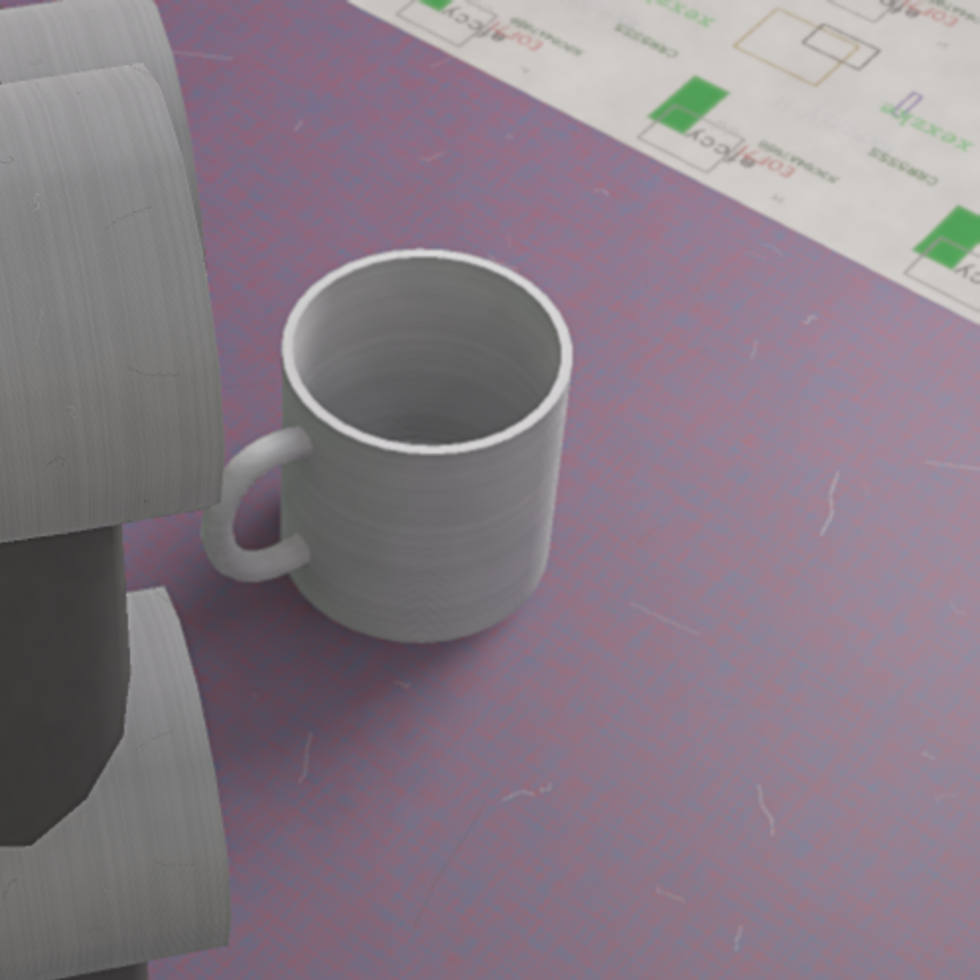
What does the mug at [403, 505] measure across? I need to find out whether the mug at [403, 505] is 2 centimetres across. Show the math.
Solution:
Distance from the camera ~ 85.6 cm
Edges: (282, 386), (552, 500)
Span in the image = sqrt((552 - 282)**2 + (500 - 386)**2) = 293 px
Focal length ~ 2720 px
Real span = distance from the camera * span in the image / focal length = 85.6 * 293 / 2720 = 9.2 cm
